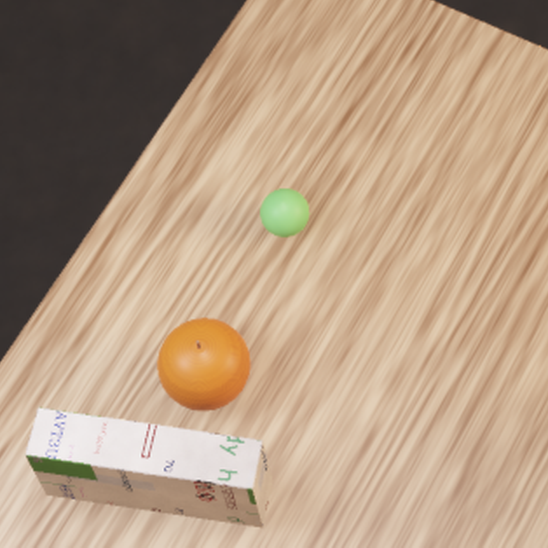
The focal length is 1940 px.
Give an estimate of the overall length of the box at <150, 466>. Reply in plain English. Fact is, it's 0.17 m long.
Along its longest axis, the box at <150, 466> measures 0.17 m.

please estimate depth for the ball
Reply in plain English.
The camera is separated from the ball by 1.45 m.

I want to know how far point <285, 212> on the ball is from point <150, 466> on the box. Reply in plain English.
The straight-line distance between point <285, 212> on the ball and point <150, 466> on the box is 0.23 m.

